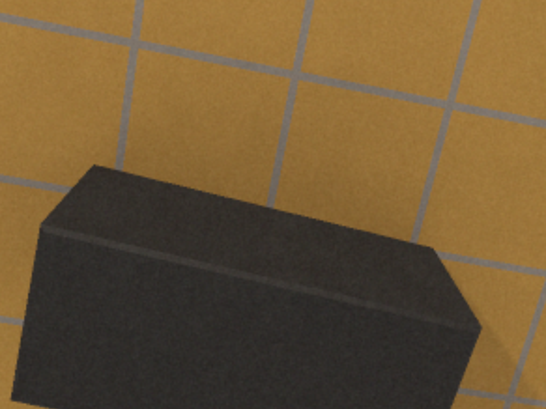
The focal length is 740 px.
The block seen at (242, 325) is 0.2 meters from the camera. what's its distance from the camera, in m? 0.2
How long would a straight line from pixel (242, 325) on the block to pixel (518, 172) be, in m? 0.118
